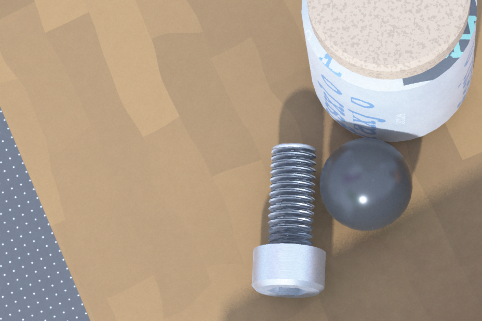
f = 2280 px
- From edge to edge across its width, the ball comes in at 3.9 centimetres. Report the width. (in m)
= 0.039
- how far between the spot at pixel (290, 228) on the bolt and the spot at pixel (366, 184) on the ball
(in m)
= 0.039
